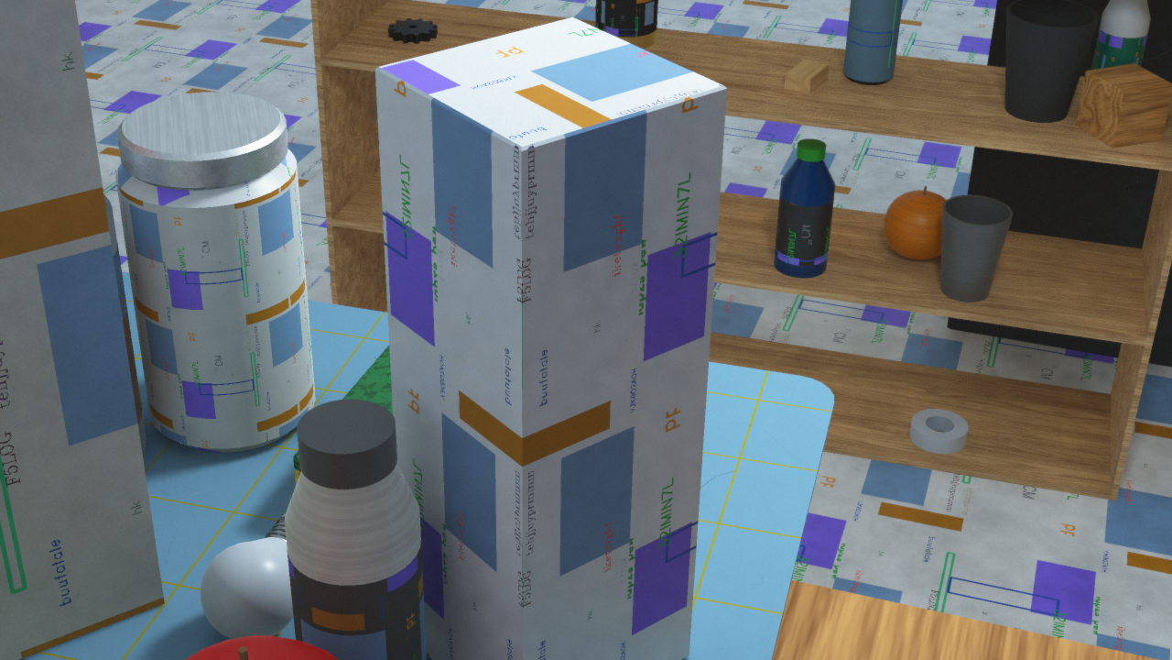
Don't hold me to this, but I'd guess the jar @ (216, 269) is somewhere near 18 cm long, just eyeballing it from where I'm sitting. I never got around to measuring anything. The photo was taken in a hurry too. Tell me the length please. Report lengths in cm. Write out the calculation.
Distance from the camera ≈ 65.5 cm
Opposite edges: (194, 92), (246, 450)
Apparent size = √((246 − 194)² + (450 − 92)²) = 362 px
Focal length ≈ 1610 px
Physical size = distance from the camera × apparent size ÷ focal length = 65.5 × 362 ÷ 1610 = 14.7 cm
